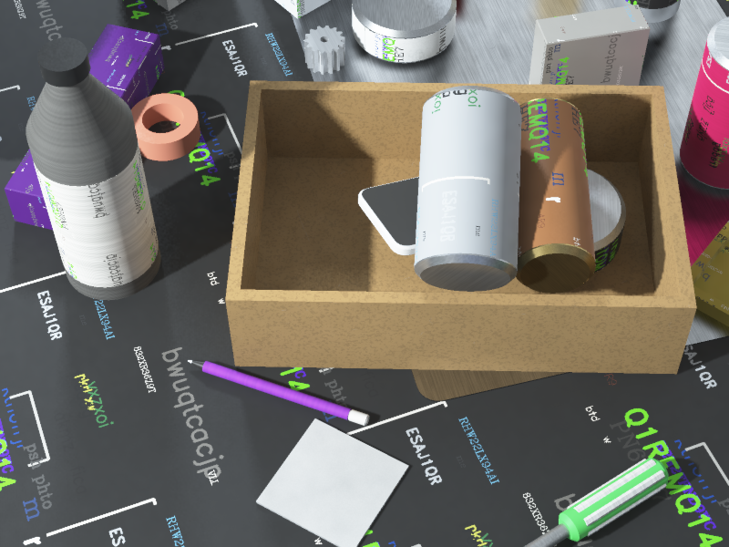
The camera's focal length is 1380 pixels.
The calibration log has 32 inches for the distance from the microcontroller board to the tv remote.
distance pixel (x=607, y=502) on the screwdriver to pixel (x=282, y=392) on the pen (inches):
8.8
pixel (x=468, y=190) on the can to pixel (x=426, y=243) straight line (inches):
1.7
